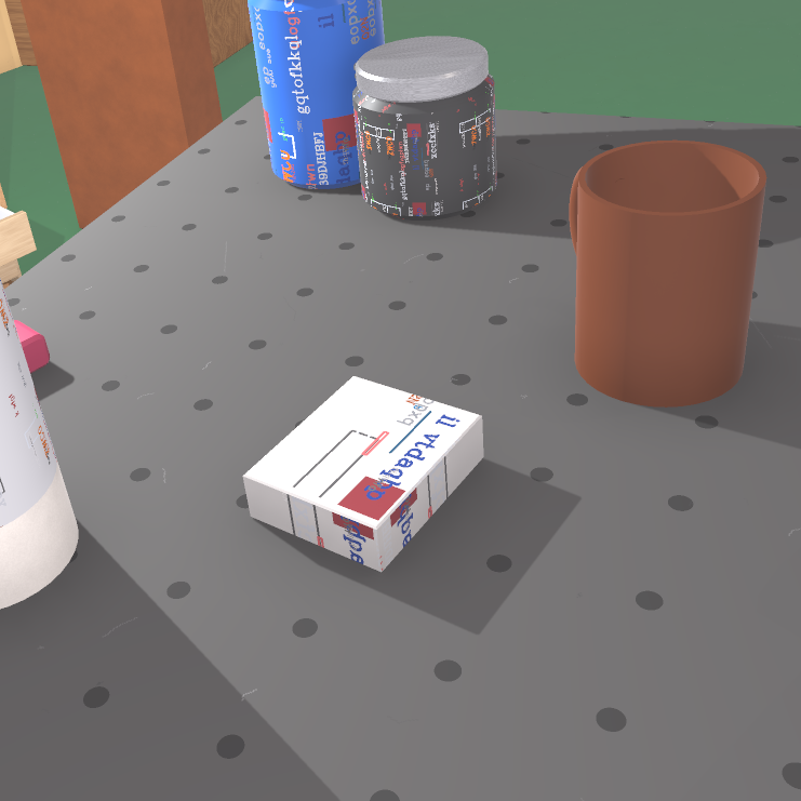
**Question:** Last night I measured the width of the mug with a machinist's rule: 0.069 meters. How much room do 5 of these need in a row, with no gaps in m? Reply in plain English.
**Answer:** Going by the figure you gave, it's 0.345 meters.

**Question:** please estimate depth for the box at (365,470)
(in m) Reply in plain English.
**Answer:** The camera is 0.418 meters from the box at (365,470).

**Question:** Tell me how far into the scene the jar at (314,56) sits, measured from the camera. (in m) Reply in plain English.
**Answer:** 0.636 meters from the camera.

